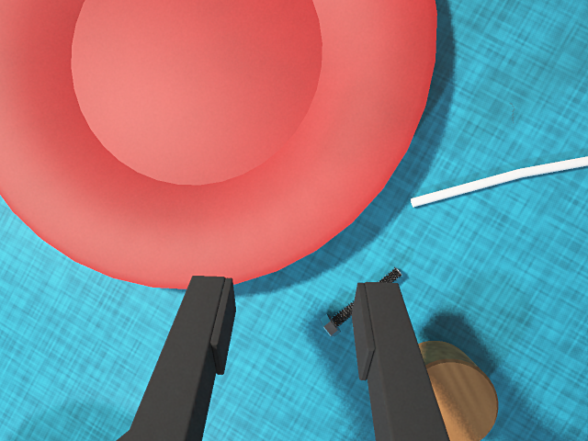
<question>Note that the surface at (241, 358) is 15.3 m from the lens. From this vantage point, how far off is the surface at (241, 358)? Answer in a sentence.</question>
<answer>About 15.3 centimeters, going by the photo. Is 15.3 m a typo?</answer>
